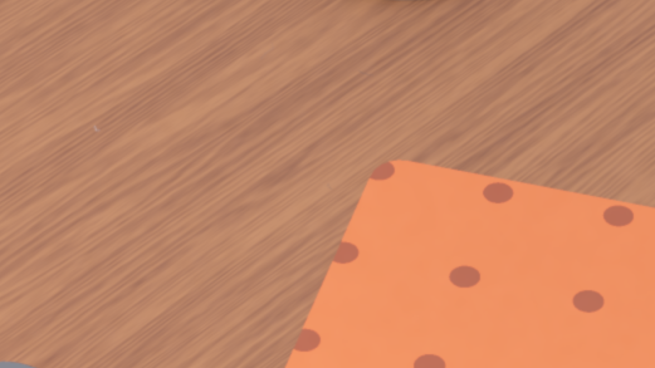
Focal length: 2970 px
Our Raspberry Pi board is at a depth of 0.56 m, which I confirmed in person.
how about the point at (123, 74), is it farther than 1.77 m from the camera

no

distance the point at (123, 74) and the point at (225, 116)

Looks like 0.06 m.

